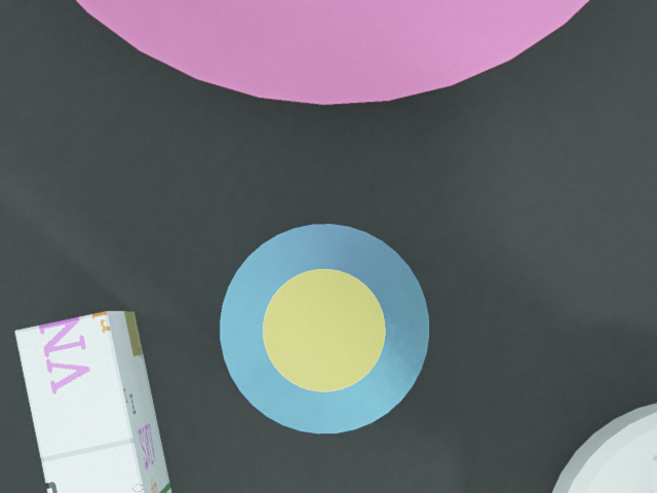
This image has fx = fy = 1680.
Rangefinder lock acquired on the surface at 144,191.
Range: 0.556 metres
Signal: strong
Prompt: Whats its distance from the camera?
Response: 0.556 metres, going by the figure you gave.

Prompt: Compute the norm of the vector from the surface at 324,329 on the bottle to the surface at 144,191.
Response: I get 0.163 metres.

